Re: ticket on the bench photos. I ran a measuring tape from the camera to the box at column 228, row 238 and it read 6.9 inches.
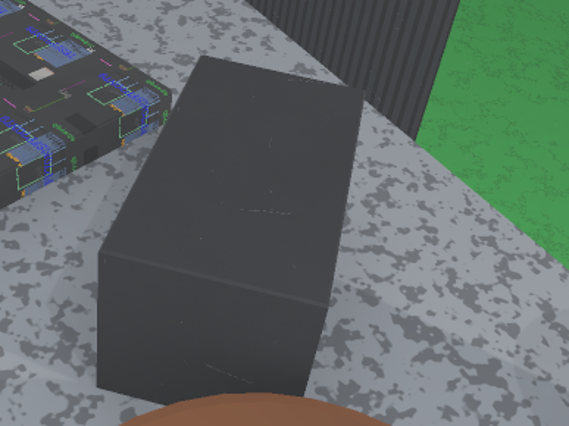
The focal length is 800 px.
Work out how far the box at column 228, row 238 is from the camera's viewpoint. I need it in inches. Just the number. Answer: 6.9
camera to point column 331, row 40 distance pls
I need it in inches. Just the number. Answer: 49.8
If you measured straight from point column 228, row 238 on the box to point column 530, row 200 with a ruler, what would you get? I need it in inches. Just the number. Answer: 52.3
